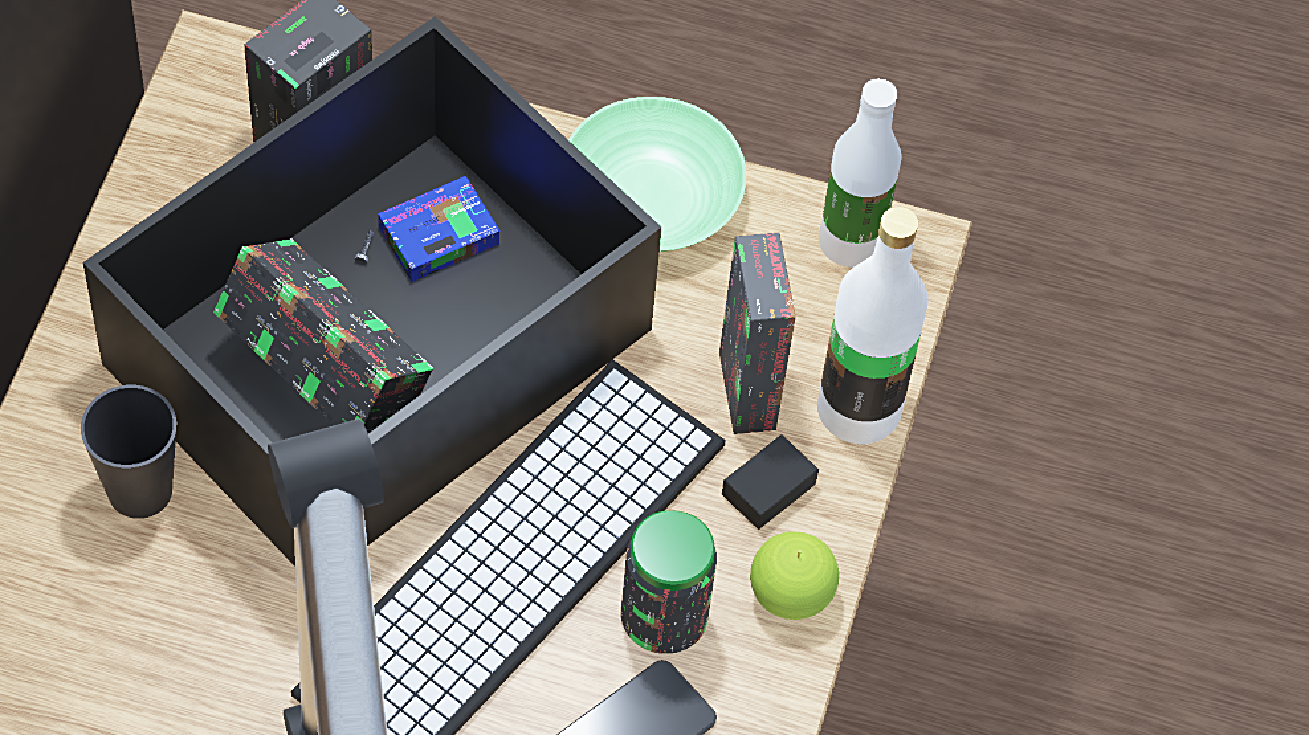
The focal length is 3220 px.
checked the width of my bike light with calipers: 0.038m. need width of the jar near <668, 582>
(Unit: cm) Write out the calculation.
Distance ≈ 268.1 cm
Edges: (624, 575), (712, 588)
Apparent size = √((712 − 624)² + (588 − 575)²) = 89 px
Physical size = distance × apparent size ÷ focal length = 268.1 × 89 ÷ 3220 = 7.4 cm
